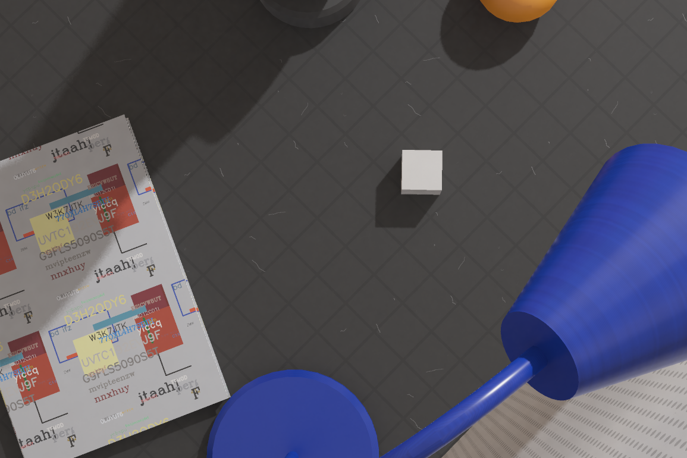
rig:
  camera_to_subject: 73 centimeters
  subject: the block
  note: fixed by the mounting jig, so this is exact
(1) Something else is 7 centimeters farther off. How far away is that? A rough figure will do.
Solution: 80 centimeters
